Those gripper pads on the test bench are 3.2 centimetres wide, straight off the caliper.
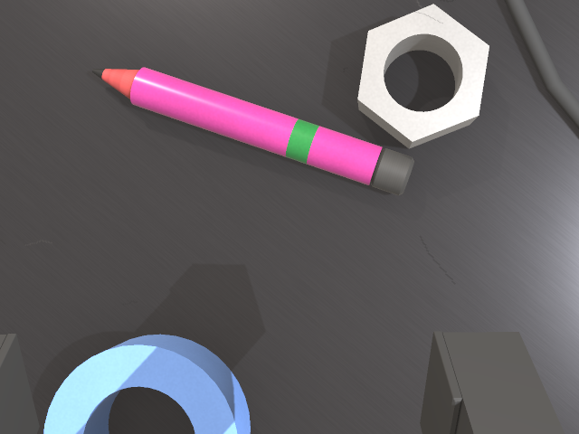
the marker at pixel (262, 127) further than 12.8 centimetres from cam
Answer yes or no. Yes
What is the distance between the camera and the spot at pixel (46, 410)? 21.4 centimetres
